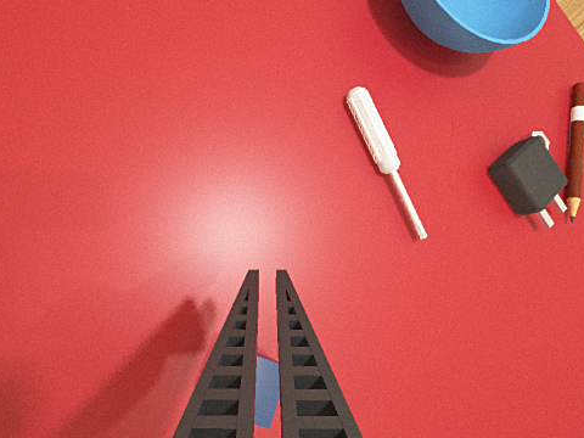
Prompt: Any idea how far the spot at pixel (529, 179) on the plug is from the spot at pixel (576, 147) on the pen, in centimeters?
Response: About 9.1 cm

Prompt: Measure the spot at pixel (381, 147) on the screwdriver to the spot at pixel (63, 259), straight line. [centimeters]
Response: About 20.6 cm

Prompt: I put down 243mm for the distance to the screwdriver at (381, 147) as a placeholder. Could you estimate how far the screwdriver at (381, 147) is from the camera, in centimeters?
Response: About 25.7 cm

